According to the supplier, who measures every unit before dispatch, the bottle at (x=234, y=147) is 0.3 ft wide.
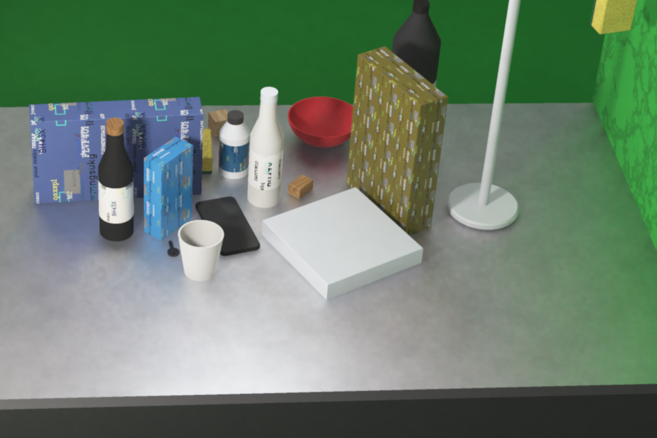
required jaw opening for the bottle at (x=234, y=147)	0.3 ft
